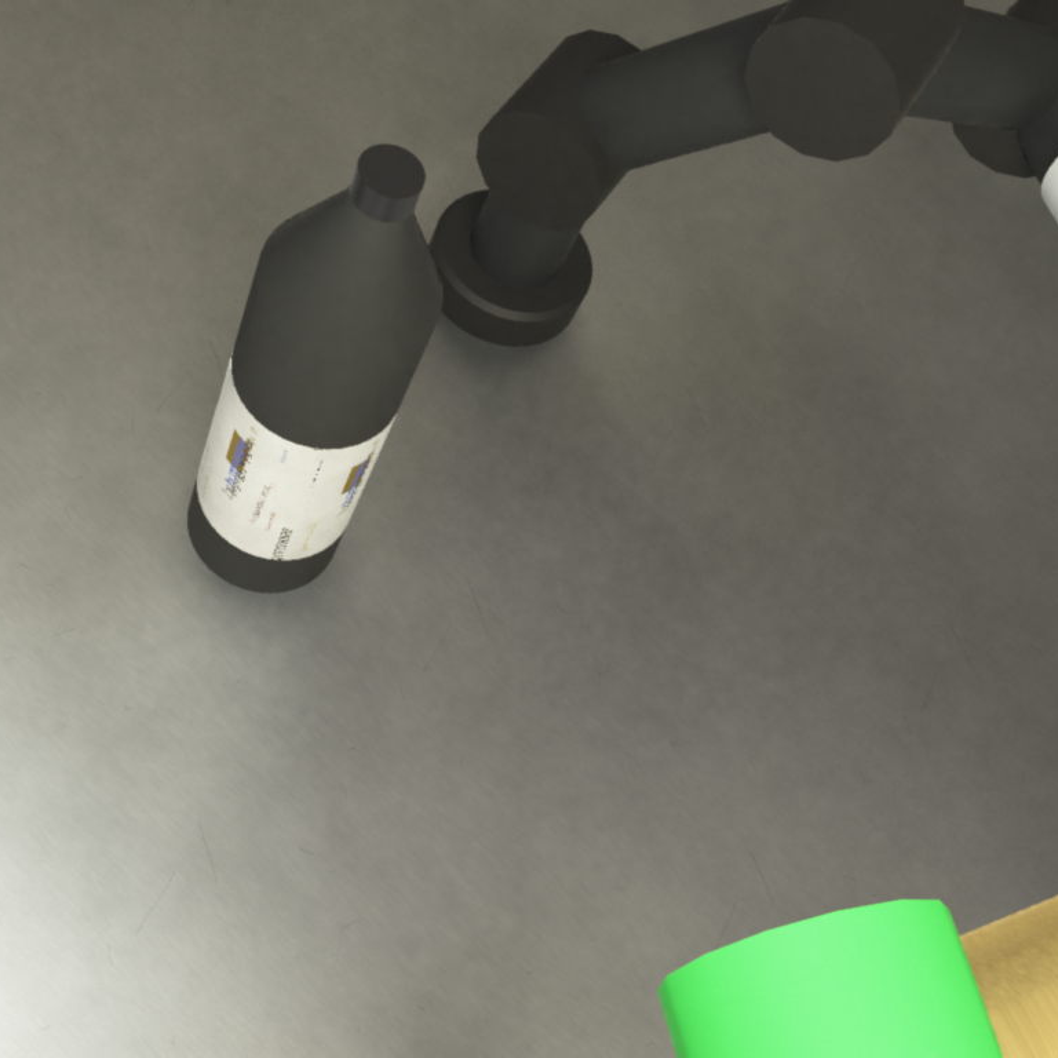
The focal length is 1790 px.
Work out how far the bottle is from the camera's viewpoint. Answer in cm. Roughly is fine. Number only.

83

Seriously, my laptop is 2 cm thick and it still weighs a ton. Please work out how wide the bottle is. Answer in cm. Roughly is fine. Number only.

8

